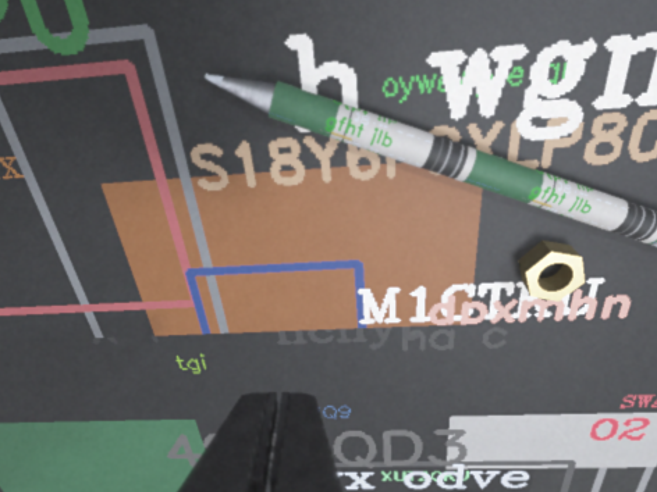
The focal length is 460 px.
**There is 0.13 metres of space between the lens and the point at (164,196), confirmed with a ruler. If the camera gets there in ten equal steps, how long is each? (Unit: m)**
0.013 metres

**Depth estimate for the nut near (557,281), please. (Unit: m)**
0.131 metres

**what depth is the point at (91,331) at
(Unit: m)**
0.153 metres

